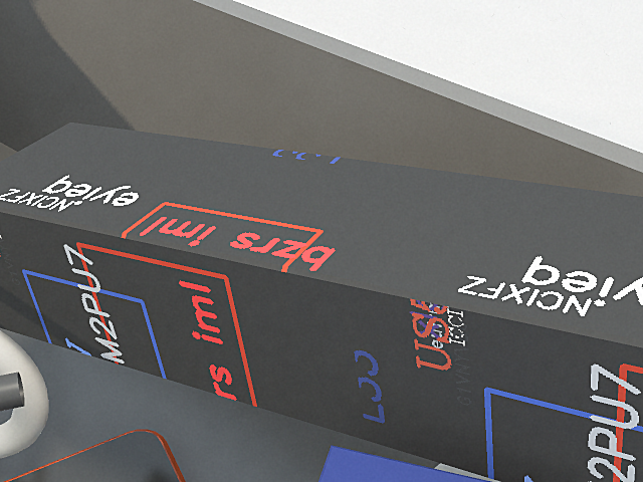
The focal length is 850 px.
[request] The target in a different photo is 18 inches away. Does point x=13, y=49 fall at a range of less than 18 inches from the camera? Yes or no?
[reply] yes
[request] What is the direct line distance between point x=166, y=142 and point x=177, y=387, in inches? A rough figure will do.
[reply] 5 inches
